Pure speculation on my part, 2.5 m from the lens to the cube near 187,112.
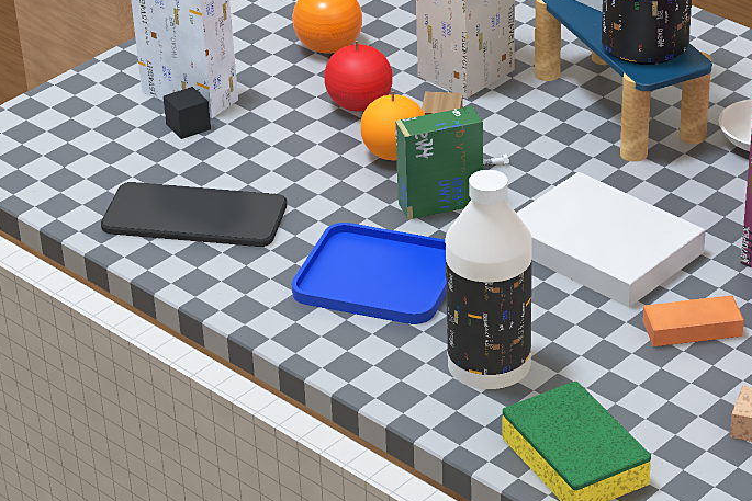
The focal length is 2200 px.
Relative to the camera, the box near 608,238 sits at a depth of 1.93 m.
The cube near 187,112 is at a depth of 2.09 m.
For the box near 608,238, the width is 0.15 m.
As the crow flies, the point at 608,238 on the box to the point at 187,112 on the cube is 0.44 m.
